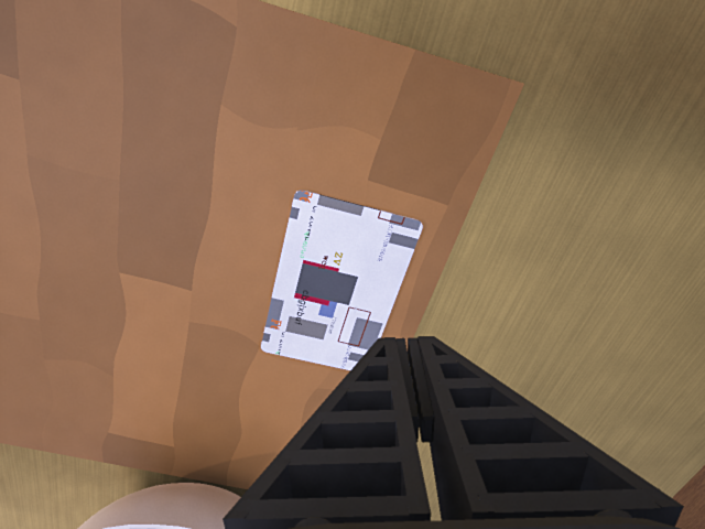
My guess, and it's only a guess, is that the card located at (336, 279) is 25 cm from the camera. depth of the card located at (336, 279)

21 cm

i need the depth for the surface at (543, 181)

18 cm

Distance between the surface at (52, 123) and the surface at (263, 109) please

8 cm

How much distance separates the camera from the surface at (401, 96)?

17 cm

